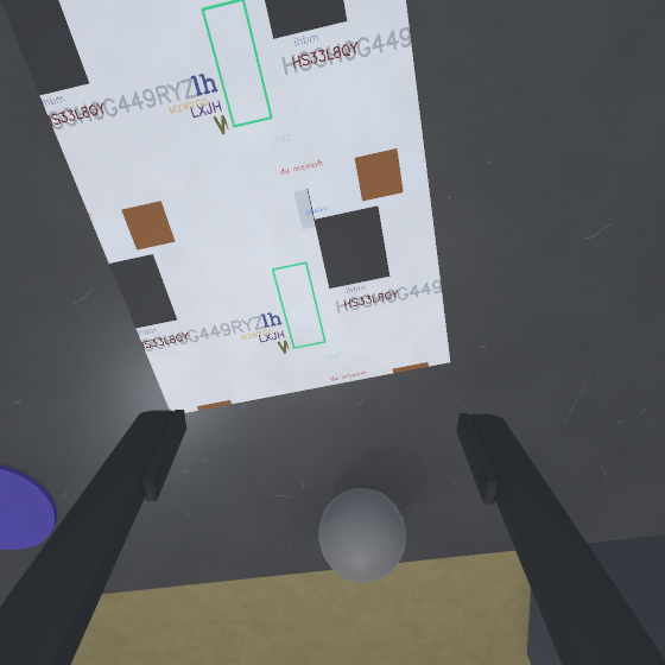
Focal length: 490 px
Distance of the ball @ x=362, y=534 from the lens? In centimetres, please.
approximately 34.4 centimetres
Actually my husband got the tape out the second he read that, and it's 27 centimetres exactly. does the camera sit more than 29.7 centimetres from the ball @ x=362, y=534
no
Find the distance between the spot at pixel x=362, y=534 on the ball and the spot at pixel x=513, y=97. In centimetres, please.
approximately 23.3 centimetres
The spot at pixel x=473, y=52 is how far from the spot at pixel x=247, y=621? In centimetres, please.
approximately 133.5 centimetres
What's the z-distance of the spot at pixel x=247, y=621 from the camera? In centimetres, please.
approximately 121.5 centimetres
